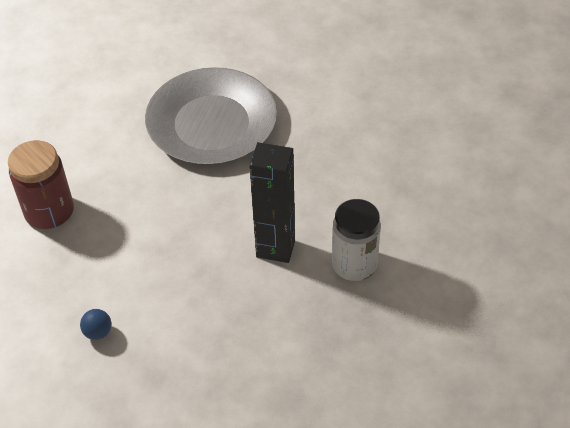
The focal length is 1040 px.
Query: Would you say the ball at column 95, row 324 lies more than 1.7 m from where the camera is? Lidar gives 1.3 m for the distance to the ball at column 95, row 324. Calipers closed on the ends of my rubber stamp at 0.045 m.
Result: no
